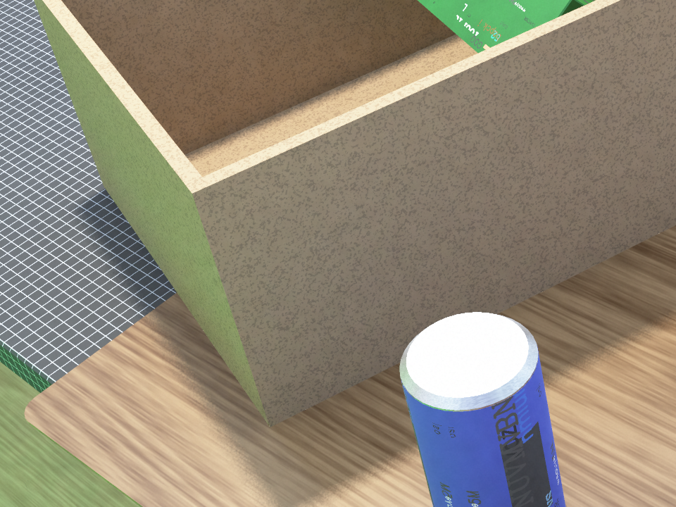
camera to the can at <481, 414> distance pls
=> It's about 72.4 centimeters away.
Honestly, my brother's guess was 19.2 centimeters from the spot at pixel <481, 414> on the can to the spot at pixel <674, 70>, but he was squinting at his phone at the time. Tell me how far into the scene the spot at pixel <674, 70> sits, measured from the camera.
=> Approximately 91.1 centimeters.
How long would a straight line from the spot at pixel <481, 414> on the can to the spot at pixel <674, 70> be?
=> About 28.9 centimeters.
